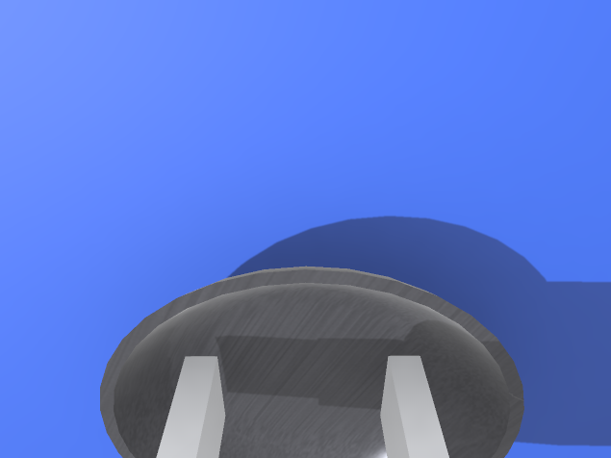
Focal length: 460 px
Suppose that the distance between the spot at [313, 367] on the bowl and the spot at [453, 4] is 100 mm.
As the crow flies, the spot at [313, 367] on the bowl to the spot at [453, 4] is 100 mm.
